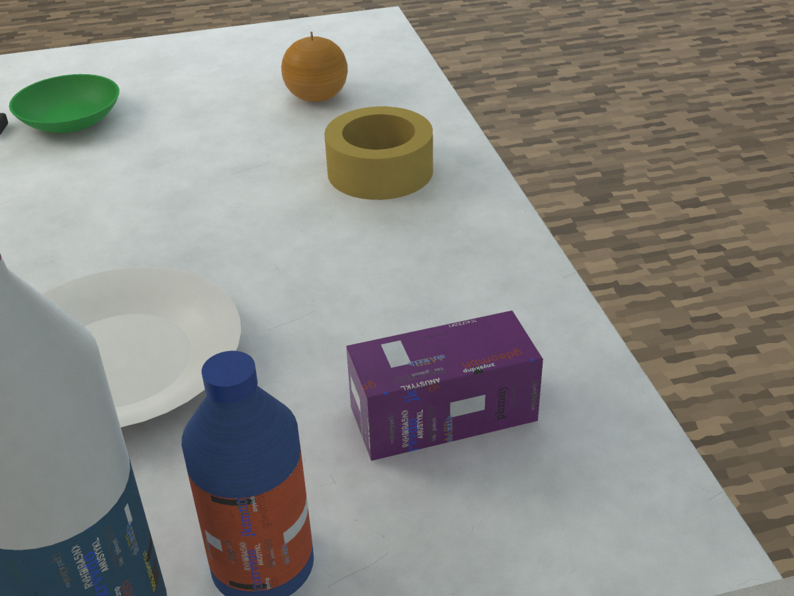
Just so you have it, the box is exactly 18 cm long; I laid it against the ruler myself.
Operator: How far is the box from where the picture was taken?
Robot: It's 86.9 cm away.
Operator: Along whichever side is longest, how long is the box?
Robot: It's 18 cm long.
